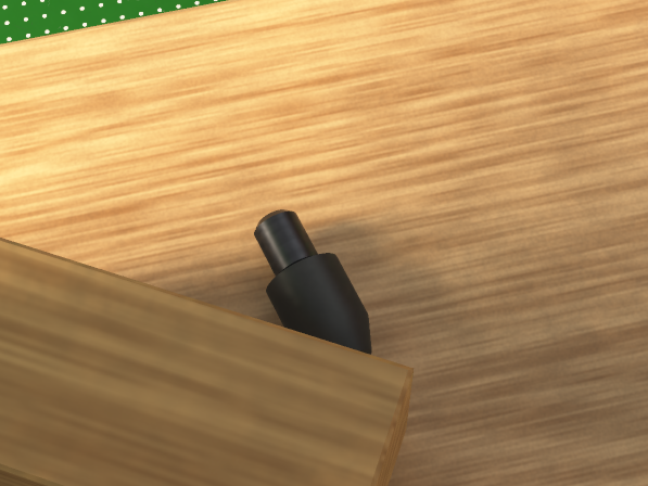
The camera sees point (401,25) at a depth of 28 cm.
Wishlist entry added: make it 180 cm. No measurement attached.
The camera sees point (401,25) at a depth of 28 cm.
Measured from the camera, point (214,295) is 25.8 cm away.
